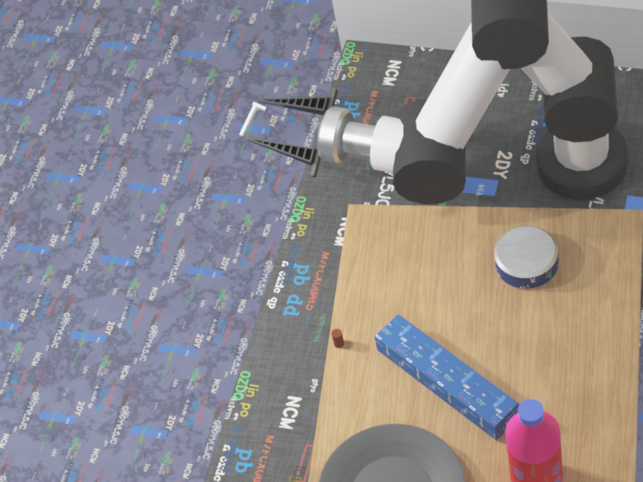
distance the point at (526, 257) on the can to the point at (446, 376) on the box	0.7 feet
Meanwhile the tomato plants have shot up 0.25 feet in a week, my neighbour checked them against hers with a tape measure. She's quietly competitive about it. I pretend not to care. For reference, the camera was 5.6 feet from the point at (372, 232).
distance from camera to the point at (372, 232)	5.6 feet
